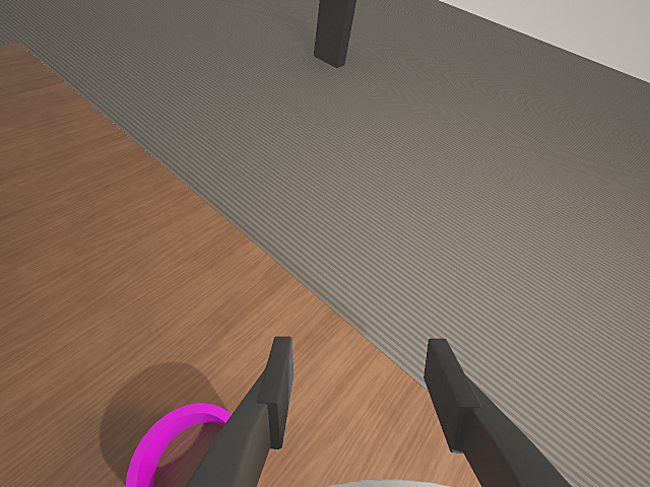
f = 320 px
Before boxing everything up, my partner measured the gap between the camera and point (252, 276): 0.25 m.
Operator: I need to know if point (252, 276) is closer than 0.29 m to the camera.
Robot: Yes
